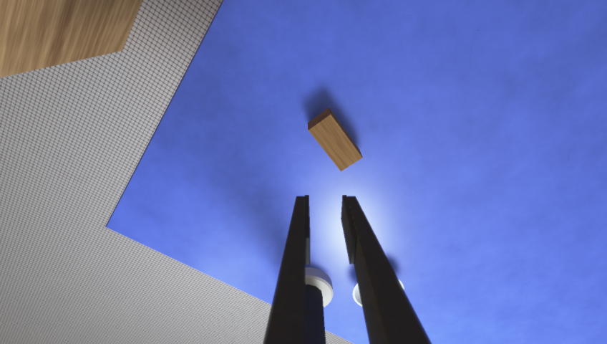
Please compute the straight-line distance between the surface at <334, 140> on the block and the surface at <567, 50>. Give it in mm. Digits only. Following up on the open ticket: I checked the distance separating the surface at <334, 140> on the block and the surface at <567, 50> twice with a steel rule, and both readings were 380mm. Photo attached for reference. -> 380
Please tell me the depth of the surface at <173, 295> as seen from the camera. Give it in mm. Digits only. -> 2006
